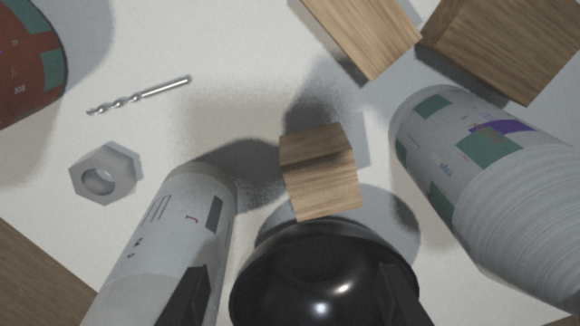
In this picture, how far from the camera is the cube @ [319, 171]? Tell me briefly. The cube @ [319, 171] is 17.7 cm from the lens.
Seen from the camera, the cube @ [319, 171] lies at a depth of 17.7 cm.
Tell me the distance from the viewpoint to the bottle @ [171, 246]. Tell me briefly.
The bottle @ [171, 246] is at a depth of 14.5 cm.
